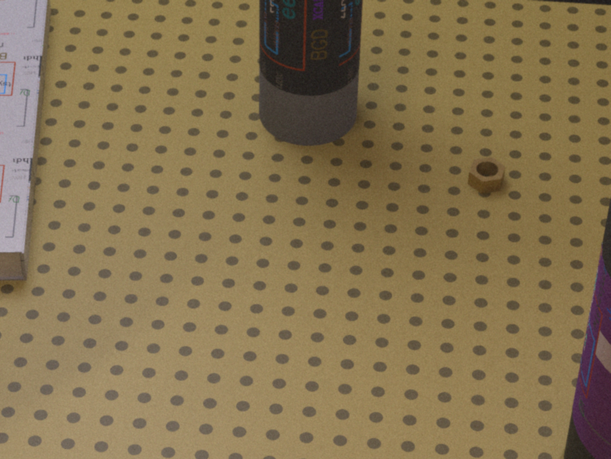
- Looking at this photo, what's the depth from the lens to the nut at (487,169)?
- About 45.7 in from the camera.
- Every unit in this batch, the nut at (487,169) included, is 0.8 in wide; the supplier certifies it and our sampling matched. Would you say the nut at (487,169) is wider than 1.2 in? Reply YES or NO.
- NO
